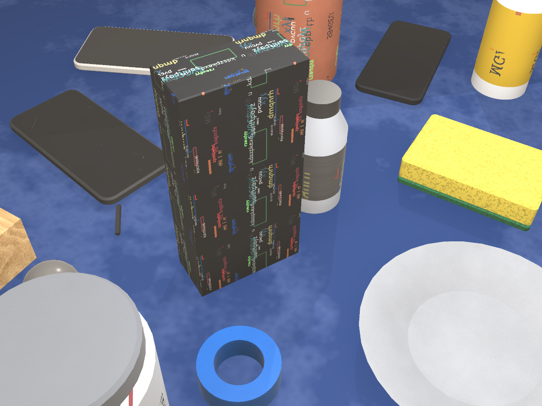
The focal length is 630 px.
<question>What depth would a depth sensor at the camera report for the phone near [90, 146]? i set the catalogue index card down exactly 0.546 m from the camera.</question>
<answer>Estimated at 0.555 m.</answer>
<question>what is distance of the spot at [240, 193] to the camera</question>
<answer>Somewhere near 0.401 m.</answer>
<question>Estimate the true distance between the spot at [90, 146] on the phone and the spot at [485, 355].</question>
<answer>I'd say 0.366 m.</answer>
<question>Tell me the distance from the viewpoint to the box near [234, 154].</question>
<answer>I'd estimate 0.375 m.</answer>
